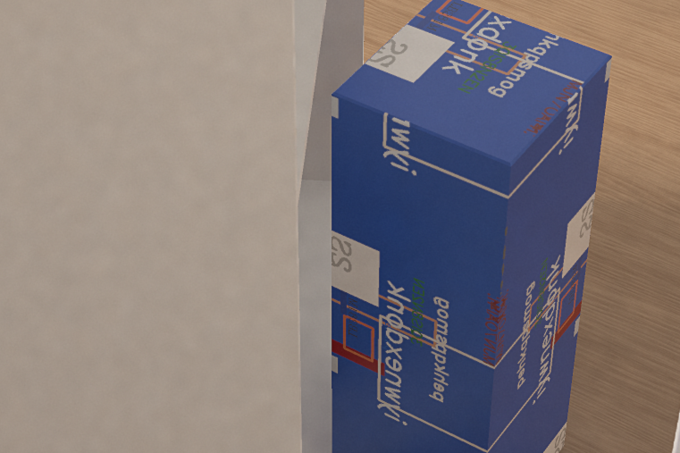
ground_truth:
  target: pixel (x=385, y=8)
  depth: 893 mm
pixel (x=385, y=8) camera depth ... 893 mm
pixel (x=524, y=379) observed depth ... 615 mm
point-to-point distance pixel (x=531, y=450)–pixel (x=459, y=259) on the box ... 116 mm
